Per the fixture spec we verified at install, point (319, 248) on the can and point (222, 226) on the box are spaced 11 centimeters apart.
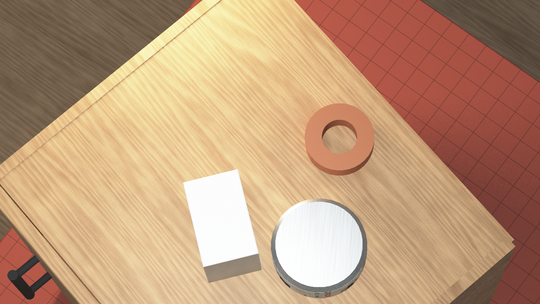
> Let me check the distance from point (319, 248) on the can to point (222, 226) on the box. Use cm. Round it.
11 centimeters
